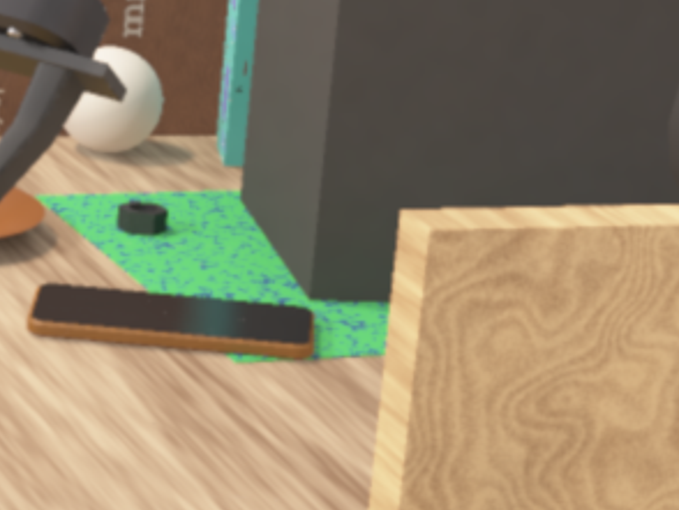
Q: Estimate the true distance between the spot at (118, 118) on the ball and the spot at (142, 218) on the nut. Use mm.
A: 161
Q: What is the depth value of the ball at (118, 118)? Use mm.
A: 1915
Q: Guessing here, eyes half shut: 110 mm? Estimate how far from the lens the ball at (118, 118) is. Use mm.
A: 1915
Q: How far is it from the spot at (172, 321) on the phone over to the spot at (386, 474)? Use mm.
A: 702
